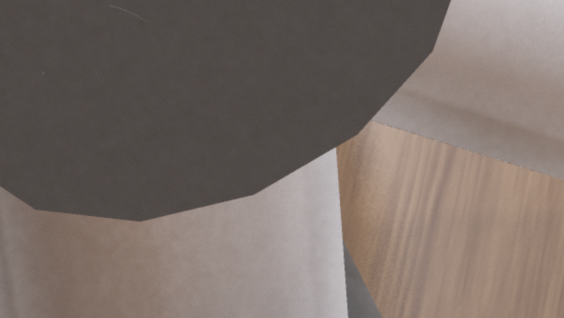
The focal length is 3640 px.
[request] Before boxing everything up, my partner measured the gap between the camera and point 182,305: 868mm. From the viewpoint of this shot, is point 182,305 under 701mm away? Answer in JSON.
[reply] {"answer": false}
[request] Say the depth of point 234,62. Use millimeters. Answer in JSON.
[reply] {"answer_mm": 786}
